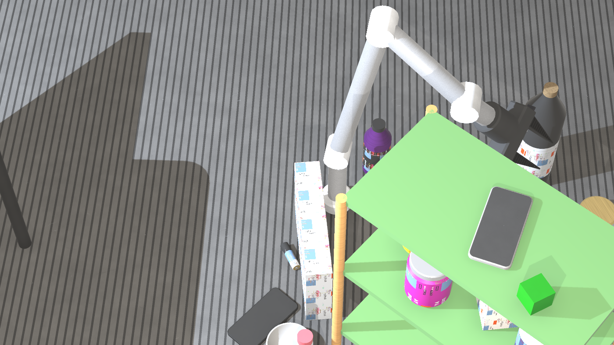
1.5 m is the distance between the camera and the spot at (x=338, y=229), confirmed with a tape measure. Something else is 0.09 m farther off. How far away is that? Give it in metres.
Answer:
1.59
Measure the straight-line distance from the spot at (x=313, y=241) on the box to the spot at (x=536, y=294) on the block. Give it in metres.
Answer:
0.54
